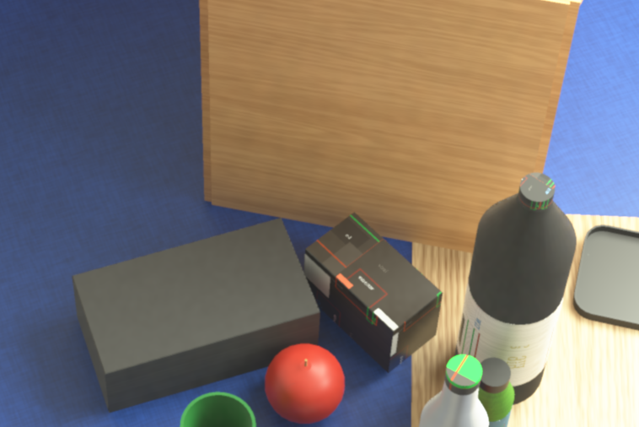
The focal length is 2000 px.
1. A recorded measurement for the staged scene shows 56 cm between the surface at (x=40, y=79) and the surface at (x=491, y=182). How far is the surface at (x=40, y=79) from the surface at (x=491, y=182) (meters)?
0.56 m.
